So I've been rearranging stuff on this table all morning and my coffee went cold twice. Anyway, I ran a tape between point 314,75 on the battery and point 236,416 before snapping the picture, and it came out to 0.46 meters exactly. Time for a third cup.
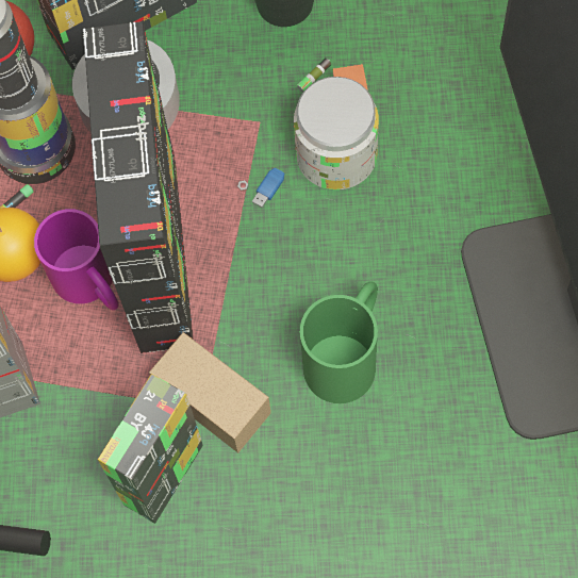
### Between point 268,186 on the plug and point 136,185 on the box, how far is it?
Roughly 0.37 meters.

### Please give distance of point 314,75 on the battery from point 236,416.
0.46 meters.

